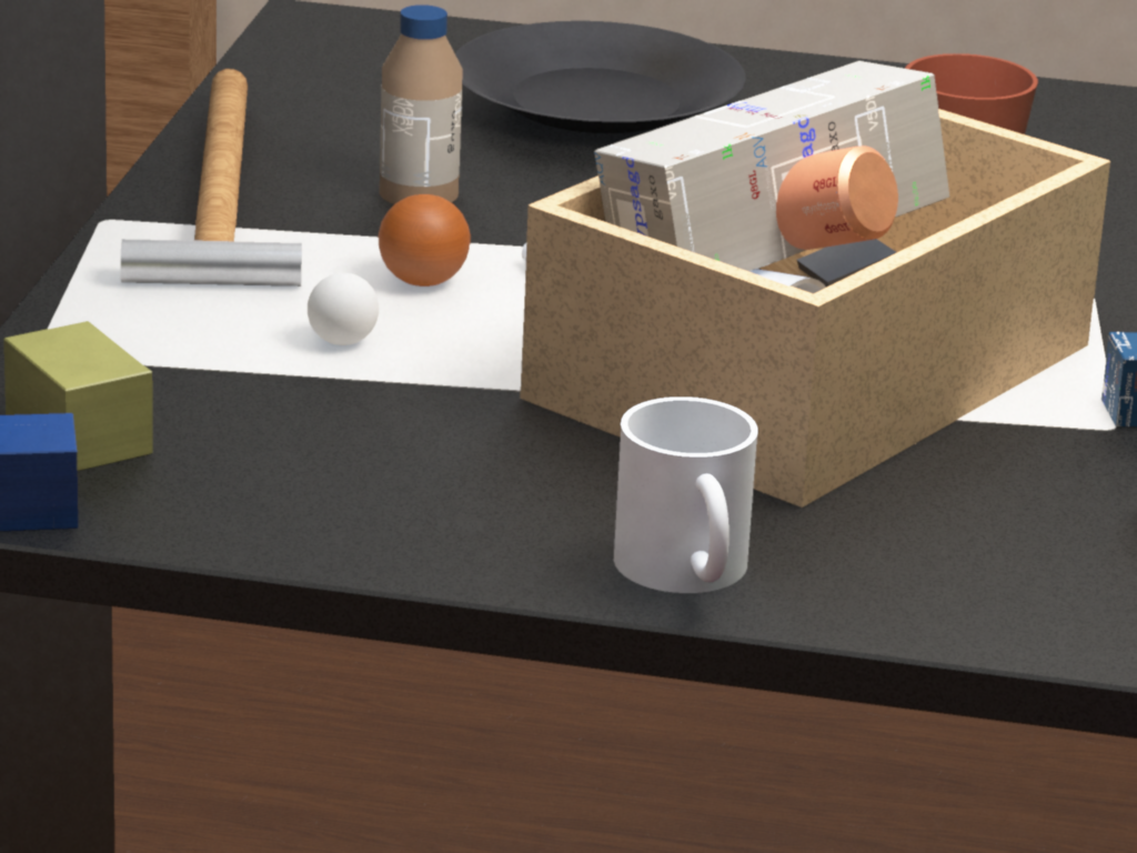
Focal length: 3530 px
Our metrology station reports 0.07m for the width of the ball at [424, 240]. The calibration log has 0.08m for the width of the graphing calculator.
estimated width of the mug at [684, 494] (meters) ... 0.09
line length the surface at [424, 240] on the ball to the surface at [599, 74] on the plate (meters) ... 0.54
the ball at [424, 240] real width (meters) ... 0.07
